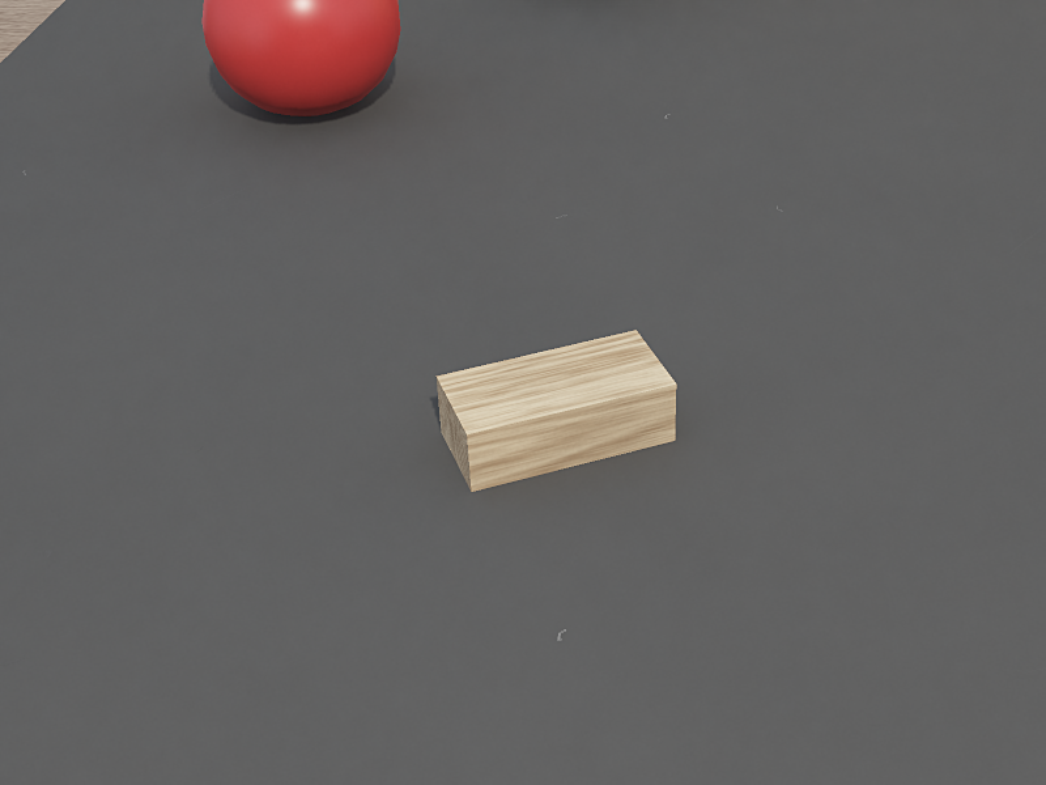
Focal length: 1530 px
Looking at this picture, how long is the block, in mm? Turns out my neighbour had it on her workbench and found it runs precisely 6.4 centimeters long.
64mm.
